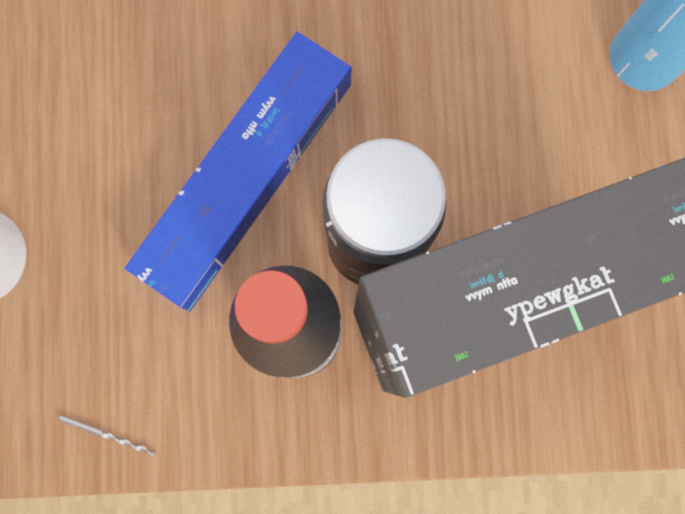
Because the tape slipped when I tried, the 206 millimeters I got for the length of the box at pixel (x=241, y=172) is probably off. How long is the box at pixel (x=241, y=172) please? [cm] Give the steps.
Distance ≈ 55.8 cm
Opposite edges: (156, 290), (327, 51)
Span in the image = √((327 − 156)² + (290 − 51)²) = 294 px
Focal length ≈ 830 px
Actual span = distance × span in the image ÷ focal length = 55.8 × 294 ÷ 830 = 19.8 cm
